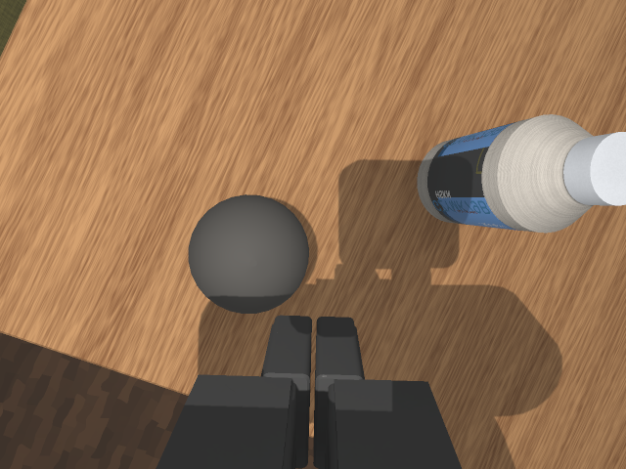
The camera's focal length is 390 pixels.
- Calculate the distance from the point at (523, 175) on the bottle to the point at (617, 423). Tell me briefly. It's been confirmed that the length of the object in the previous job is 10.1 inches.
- 11.2 inches or so.
